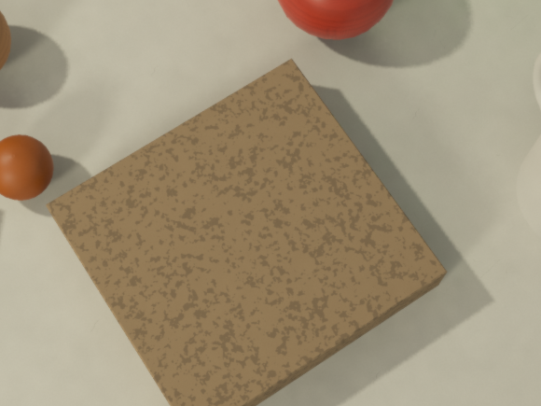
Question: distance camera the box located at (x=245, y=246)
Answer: about 24.6 inches

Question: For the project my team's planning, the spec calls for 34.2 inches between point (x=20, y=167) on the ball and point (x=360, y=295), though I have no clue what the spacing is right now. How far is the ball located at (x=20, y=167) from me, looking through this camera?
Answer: about 25 inches

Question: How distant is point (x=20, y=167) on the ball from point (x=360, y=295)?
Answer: about 8.3 inches

